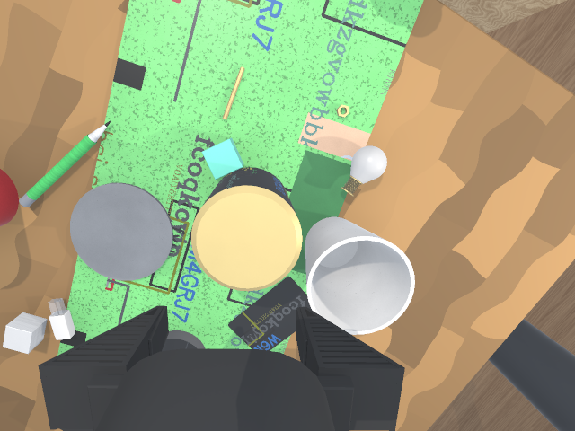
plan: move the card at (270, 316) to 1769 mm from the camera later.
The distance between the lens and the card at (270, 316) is 358 mm.
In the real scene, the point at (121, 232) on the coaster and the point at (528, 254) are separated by 407 mm, point to point.
